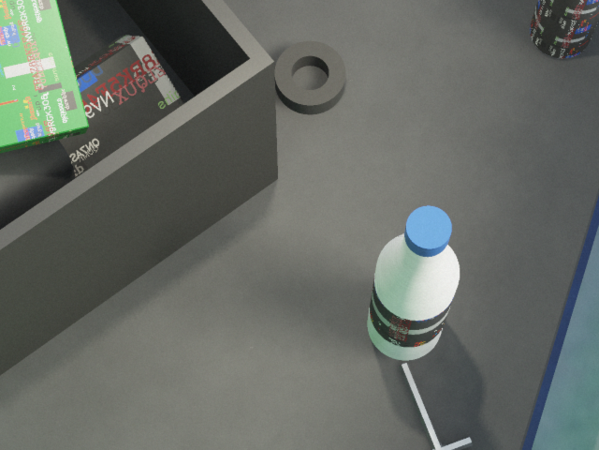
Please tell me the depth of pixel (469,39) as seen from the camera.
about 1257 millimetres
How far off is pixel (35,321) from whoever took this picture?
about 1108 millimetres
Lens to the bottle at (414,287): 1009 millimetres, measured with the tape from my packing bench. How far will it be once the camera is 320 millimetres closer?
689 millimetres
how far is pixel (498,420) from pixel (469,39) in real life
about 334 millimetres
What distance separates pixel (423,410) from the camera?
about 1138 millimetres
